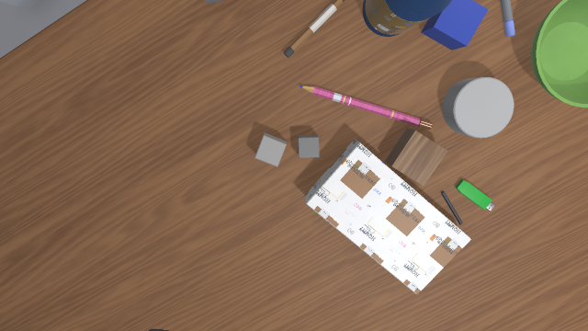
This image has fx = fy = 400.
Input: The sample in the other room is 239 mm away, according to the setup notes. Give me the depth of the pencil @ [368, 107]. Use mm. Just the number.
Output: 388
